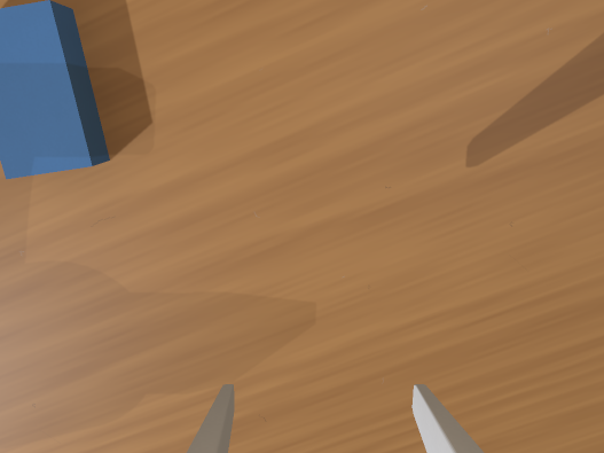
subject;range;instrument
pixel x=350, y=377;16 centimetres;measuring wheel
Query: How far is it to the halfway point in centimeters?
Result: 8cm
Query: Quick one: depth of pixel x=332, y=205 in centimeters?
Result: 14.4cm
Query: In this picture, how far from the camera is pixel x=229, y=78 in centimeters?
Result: 13.3cm
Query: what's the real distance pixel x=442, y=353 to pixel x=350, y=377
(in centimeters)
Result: 3.2cm
